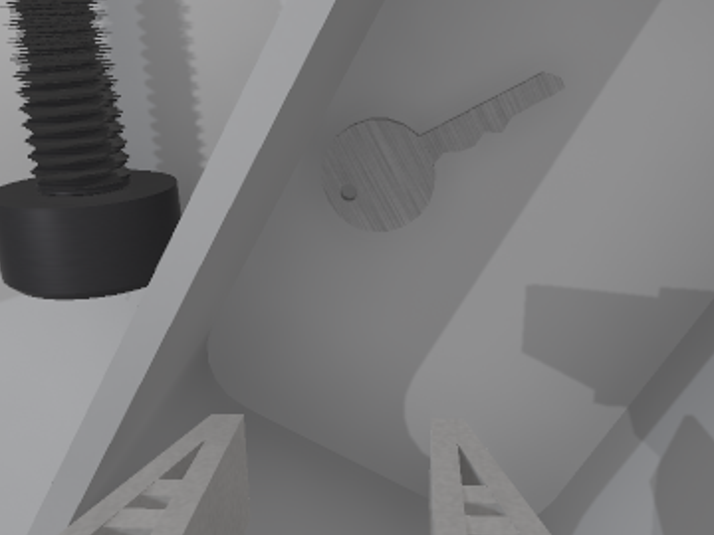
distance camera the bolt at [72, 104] 6 in
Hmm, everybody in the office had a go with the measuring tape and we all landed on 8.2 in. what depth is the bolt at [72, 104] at 8.2 in
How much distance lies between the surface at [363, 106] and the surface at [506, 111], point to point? 1.7 in
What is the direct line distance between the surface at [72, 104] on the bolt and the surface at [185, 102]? 1.6 in
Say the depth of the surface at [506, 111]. 8.8 in
